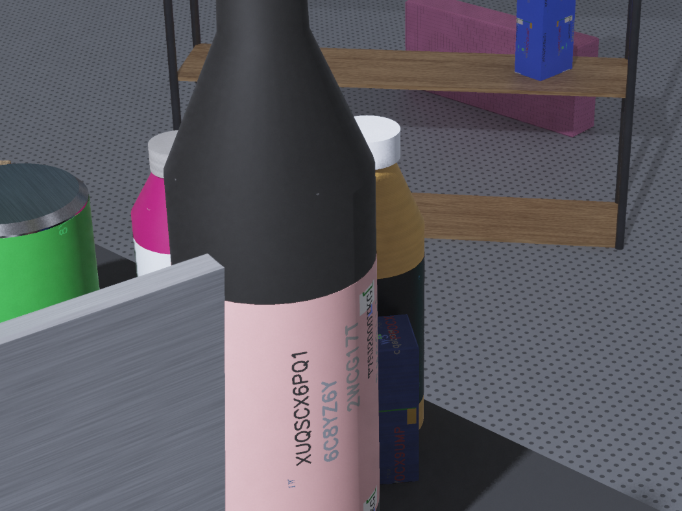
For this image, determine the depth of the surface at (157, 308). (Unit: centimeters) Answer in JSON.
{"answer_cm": 39.9}
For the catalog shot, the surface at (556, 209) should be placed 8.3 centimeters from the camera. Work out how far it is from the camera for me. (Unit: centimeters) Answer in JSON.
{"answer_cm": 287.1}
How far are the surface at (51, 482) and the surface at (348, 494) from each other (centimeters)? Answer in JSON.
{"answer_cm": 19.7}
